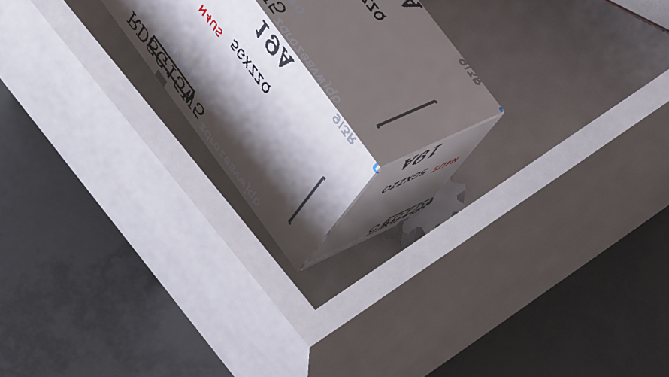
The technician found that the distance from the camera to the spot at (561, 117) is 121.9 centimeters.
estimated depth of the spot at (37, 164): 120 centimeters
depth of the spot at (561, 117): 121.9 centimeters
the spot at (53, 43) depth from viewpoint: 108.3 centimeters
